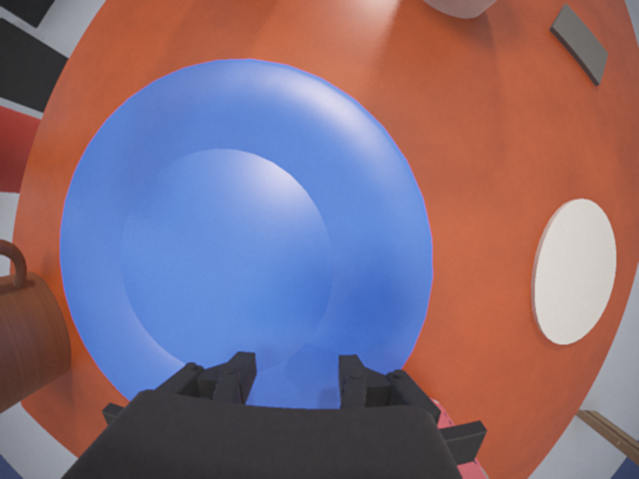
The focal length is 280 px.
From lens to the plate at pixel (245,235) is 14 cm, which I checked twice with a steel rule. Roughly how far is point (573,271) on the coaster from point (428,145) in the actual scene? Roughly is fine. 14 cm.
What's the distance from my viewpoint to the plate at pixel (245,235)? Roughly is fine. 14 cm.
